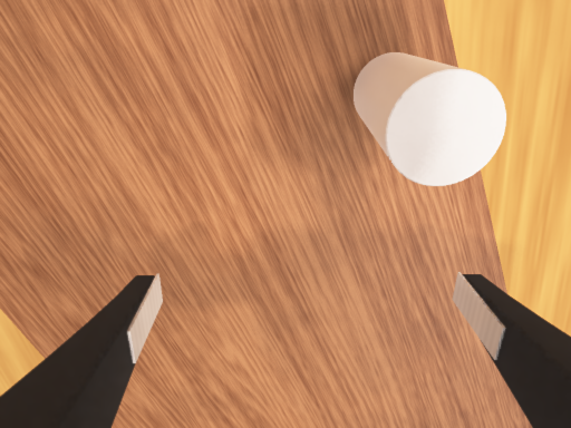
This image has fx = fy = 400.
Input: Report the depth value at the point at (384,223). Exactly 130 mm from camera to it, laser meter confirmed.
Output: 130 mm
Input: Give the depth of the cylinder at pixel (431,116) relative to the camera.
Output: 70 mm
